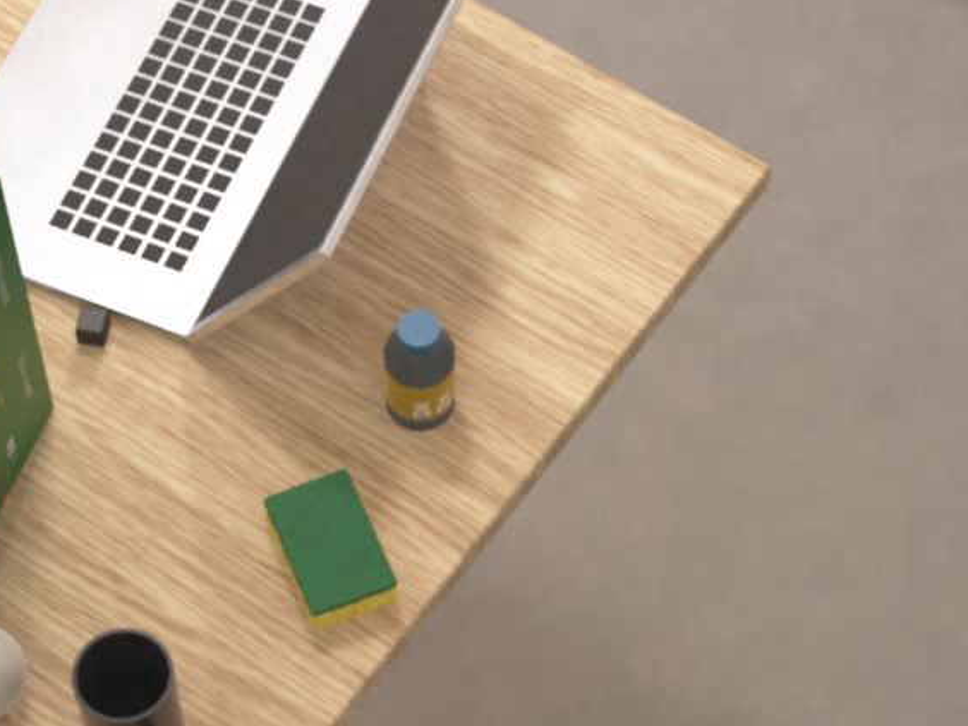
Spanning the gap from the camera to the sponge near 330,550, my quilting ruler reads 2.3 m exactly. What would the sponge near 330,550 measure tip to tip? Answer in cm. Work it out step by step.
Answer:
Depth = 230.0 cm (given)
Edge pixels: (303, 484), (358, 612)
Apparent size = √((358 − 303)² + (612 − 484)²) = 139 px
Focal length ≈ 2980 px
Real size = depth × apparent size ÷ focal length = 230.0 × 139 ÷ 2980 = 10.7 cm
